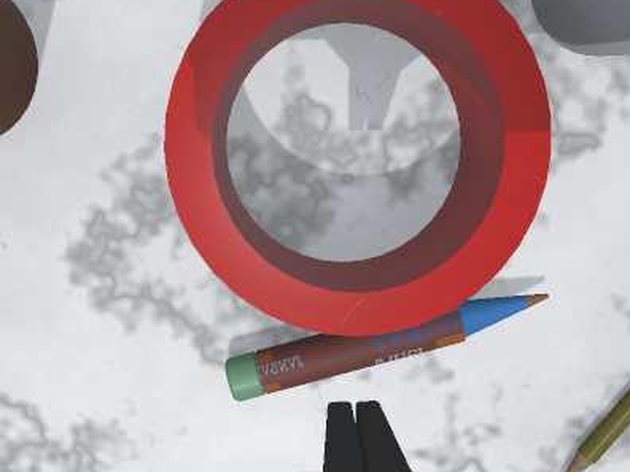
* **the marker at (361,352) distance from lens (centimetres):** 23
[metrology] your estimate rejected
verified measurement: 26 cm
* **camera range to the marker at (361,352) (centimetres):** 26
